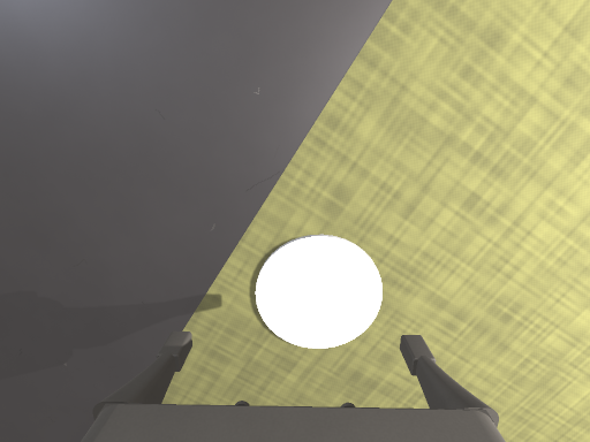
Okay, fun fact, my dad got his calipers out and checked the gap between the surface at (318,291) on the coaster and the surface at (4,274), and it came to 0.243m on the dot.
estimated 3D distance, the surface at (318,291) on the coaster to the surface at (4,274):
0.243m.
